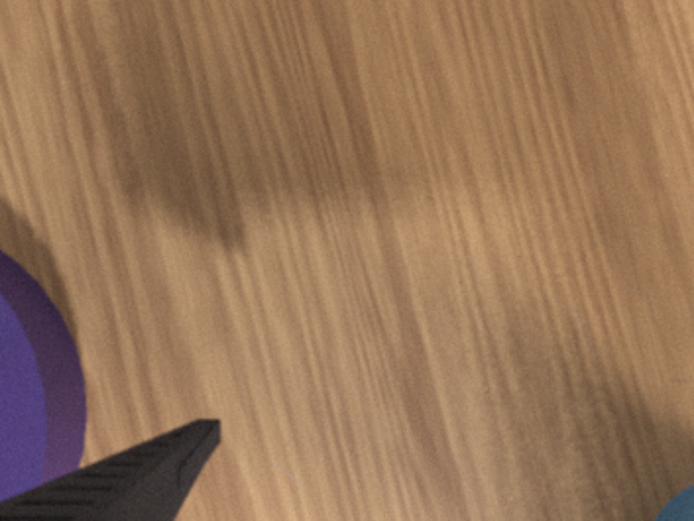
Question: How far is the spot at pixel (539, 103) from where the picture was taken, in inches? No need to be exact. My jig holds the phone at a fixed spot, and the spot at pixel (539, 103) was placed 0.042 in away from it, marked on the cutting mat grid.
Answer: That 0.042 in doesn't fit this picture. I'd estimate 8 in.

